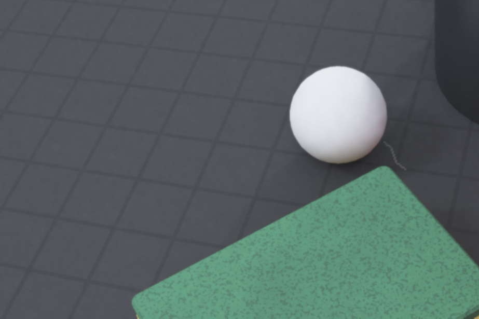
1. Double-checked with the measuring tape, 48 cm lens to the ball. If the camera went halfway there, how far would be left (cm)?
That comes to 24 cm.
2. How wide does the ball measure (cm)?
4.8 cm wide.
